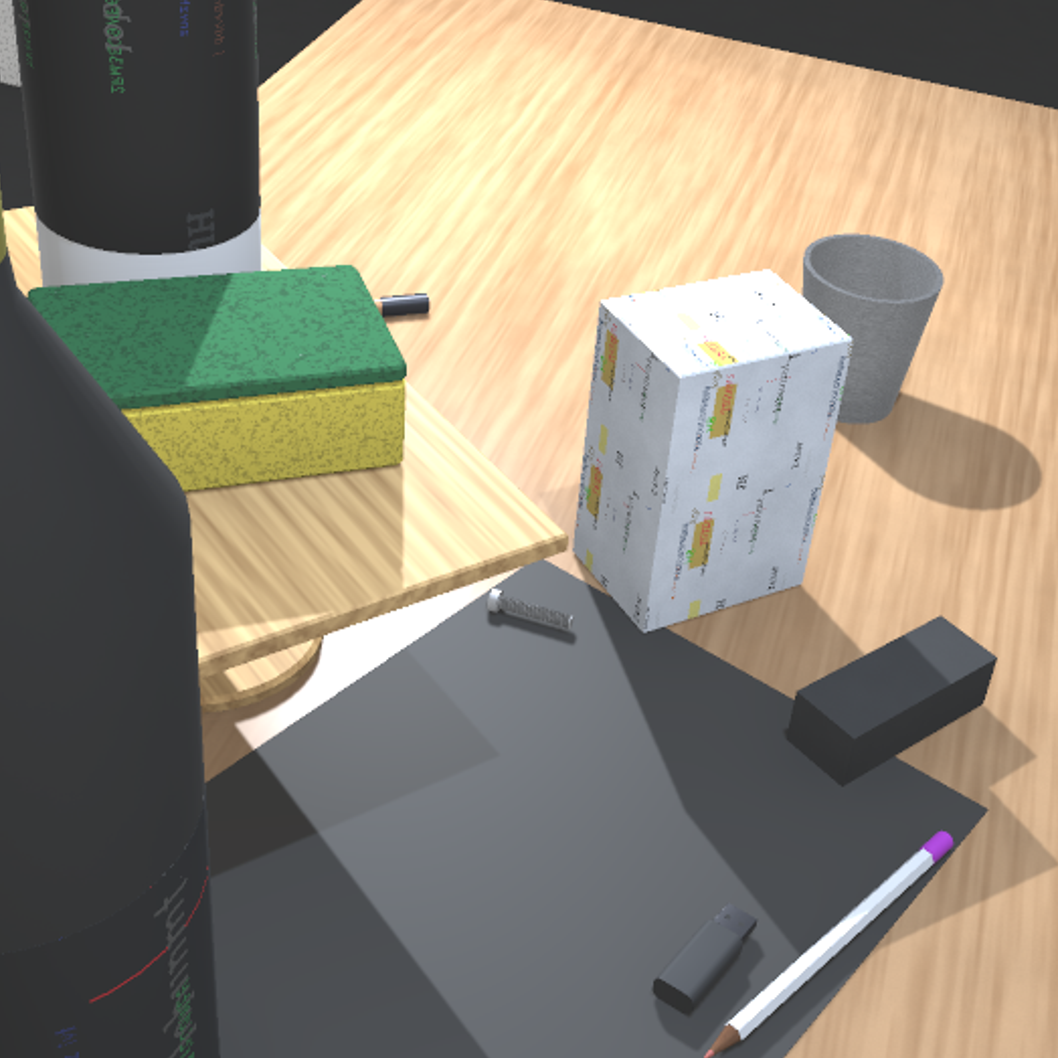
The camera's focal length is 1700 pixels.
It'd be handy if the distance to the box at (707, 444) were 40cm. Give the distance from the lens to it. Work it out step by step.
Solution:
Actual size ≈ 10.0 cm
Endpoints: (585, 437), (826, 464)
Size in the image = √((826 − 585)² + (464 − 437)²) = 243 px
Depth = focal length × actual size / size in the image = 1700 × 10.0 / 243 = 70.0 cm
